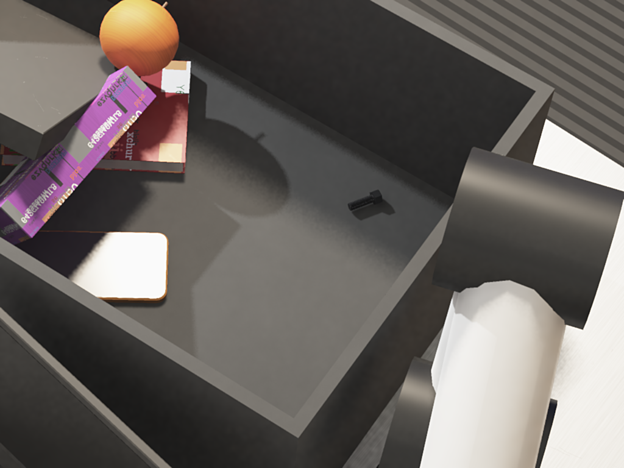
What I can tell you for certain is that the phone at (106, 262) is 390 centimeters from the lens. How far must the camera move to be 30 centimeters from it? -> That comes to 360 centimeters.
